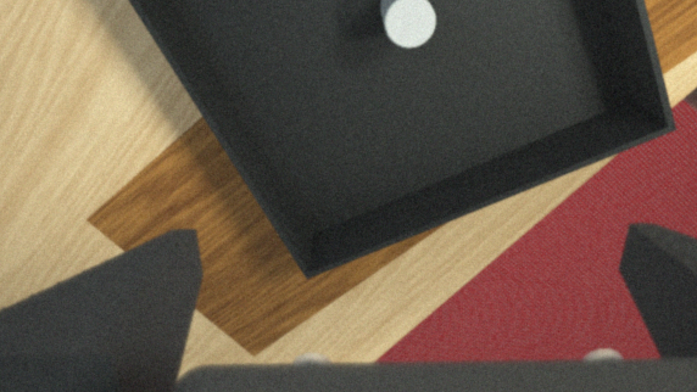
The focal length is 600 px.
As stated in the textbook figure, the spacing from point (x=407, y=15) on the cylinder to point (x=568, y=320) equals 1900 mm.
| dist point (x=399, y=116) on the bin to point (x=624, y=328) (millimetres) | 1892 |
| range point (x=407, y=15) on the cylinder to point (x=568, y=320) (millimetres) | 1900 |
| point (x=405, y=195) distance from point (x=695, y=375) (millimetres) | 579 |
